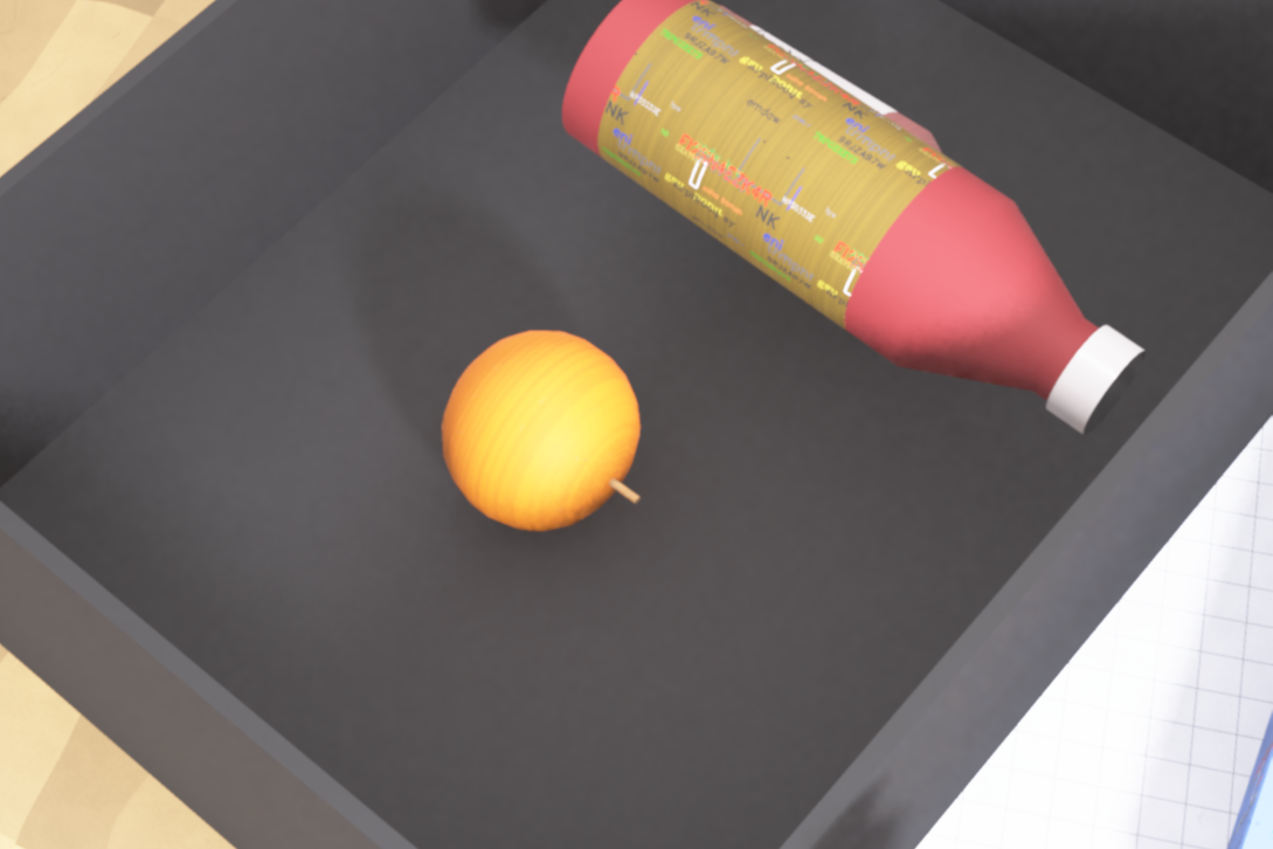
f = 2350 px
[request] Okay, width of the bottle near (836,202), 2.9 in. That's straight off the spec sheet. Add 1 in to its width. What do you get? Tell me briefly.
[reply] It works out to 3.9 in.
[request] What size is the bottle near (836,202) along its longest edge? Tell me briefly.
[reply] It's 9.5 in long.
